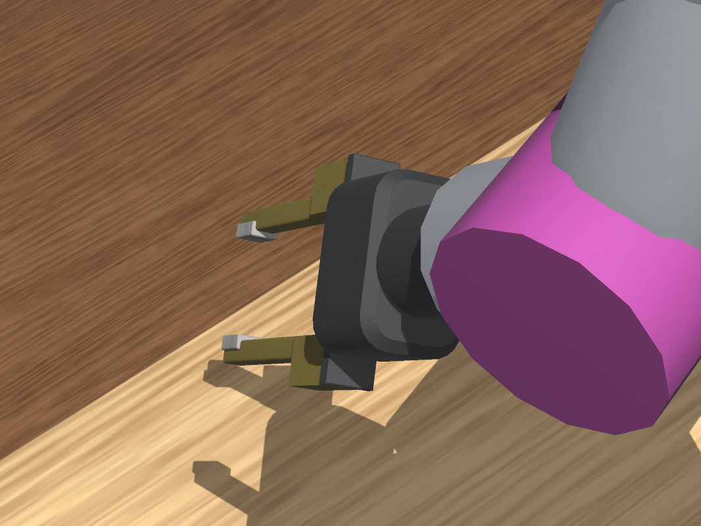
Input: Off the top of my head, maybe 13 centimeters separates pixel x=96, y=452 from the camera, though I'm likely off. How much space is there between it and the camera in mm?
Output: ~1040 millimetres.
